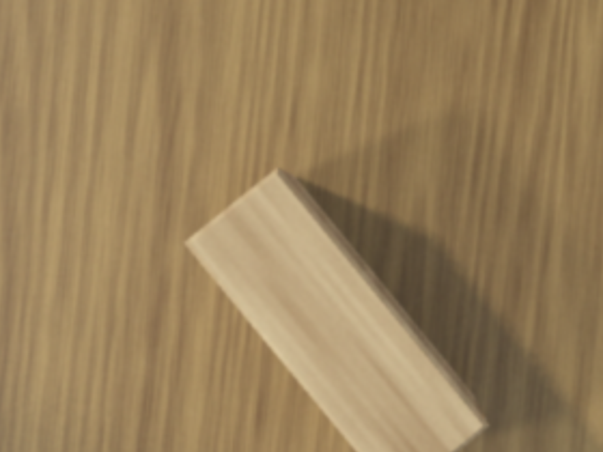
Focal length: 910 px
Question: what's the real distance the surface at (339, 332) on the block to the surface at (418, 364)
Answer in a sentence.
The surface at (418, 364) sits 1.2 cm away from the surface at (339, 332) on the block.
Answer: You said it's 1.2 cm.

